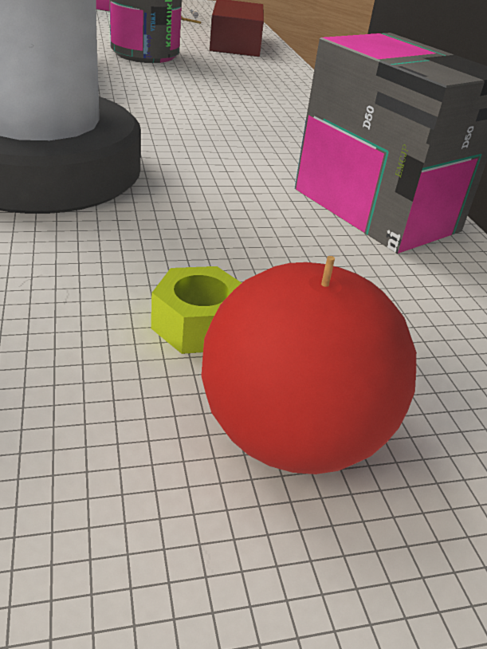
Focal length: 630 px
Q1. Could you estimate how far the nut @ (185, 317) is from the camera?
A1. Roughly 0.263 meters

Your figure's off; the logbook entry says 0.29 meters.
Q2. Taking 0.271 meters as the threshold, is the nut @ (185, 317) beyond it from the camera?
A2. Yes

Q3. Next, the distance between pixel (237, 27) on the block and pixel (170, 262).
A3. Roughly 0.49 meters

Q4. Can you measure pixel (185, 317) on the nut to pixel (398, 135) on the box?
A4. Roughly 0.184 meters

